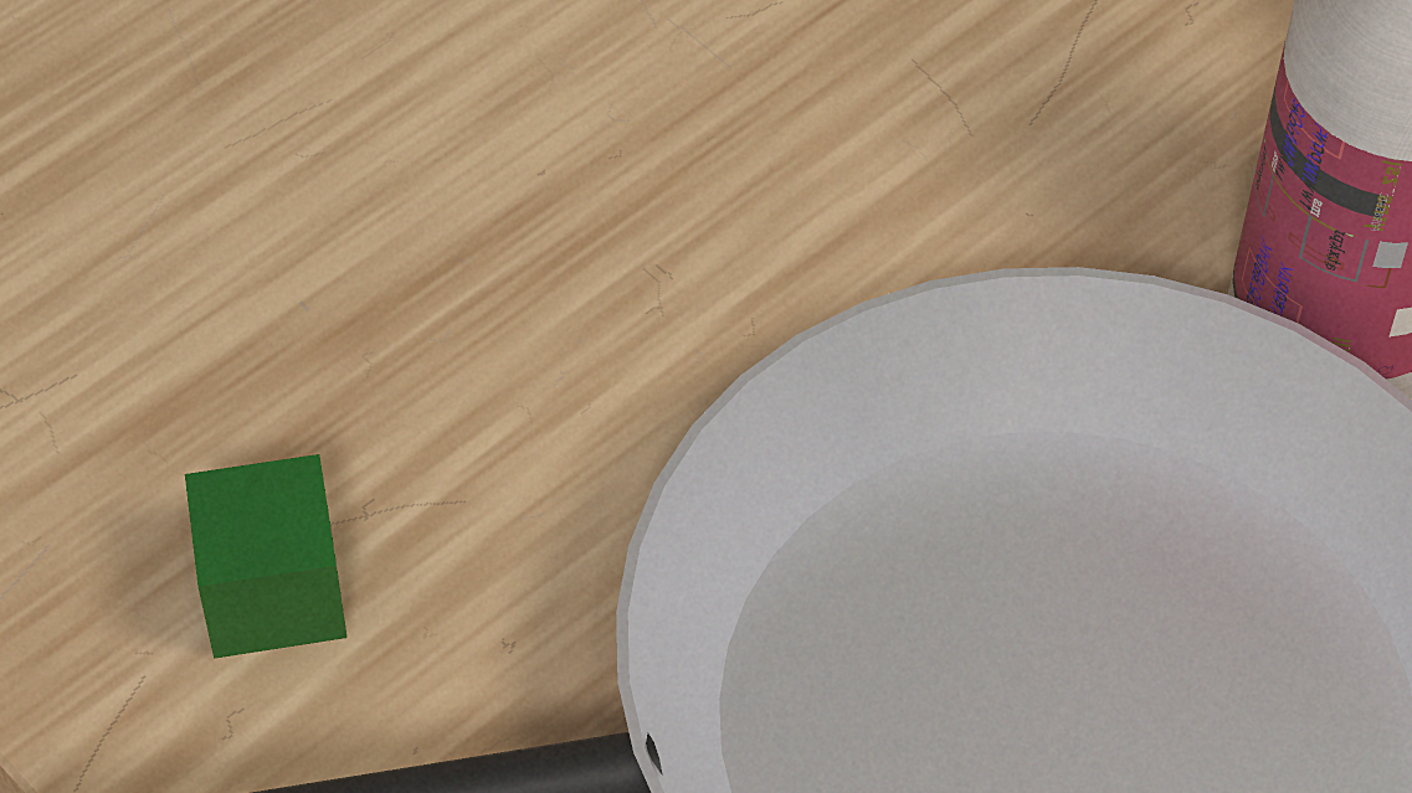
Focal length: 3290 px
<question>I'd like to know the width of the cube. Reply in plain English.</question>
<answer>Looks like 0.037 m.</answer>
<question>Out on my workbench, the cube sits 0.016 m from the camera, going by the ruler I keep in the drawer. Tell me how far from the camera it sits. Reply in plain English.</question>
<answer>I think there's been a mix-up: it looks like 0.866 m, not 0.016 m.</answer>
